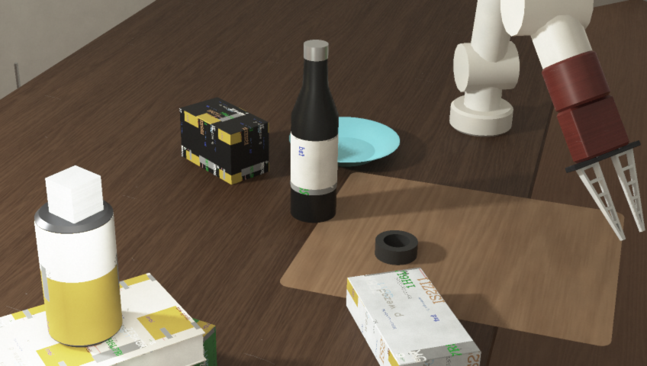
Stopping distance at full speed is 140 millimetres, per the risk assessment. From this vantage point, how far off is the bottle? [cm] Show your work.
Real span ≈ 23.5 cm
Edge pixels: (314, 40), (314, 222)
Apparent span = 222 − 40 = 182 px
Focal length ≈ 1020 px
Distance = focal length × real span ÷ apparent span = 1020 × 23.5 ÷ 182 = 131.7 cm
